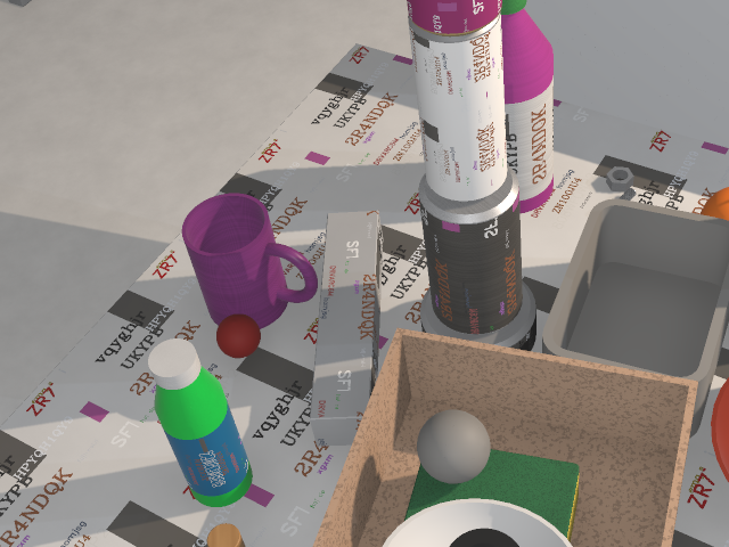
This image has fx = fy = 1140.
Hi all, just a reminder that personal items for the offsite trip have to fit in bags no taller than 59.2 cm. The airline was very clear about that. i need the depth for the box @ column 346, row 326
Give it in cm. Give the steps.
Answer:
Actual size ≈ 4.5 cm
Edges: (318, 326), (378, 331)
Apparent size = √((378 - 318)² + (331 - 326)²) = 60 px
Distance = focal length × actual size / apparent size = 1140 × 4.5 / 60 = 85.5 cm
